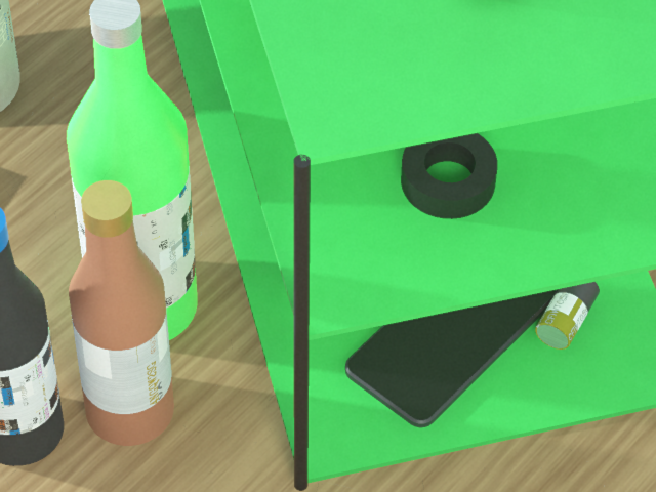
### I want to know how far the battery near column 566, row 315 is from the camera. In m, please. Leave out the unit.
1.52

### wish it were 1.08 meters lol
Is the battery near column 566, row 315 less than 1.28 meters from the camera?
no

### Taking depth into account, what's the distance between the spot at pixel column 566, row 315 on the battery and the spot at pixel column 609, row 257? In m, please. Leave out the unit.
0.15

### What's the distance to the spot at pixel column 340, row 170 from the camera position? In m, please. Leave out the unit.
1.41

